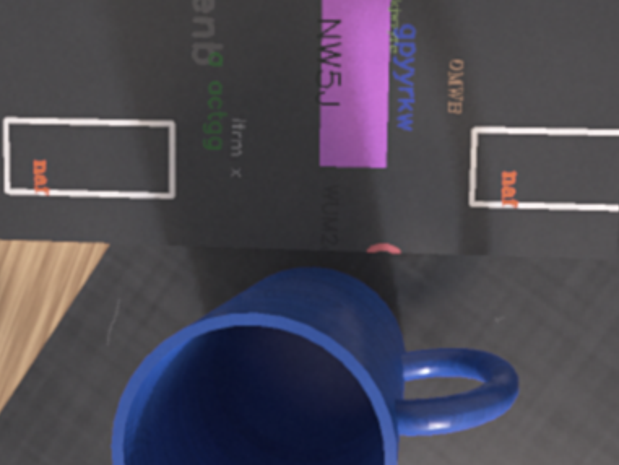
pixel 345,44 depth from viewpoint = 269 millimetres
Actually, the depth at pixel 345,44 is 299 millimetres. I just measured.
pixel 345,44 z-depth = 299 millimetres
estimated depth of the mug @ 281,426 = 336 millimetres
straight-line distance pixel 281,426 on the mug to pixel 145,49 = 167 millimetres
